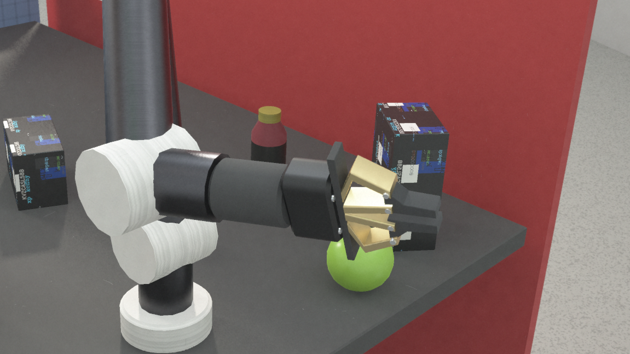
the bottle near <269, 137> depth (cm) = 121
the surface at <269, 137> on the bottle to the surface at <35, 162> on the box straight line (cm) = 29.7
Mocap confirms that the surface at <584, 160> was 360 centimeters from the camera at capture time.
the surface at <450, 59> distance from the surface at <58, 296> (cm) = 58.4
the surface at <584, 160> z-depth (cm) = 360
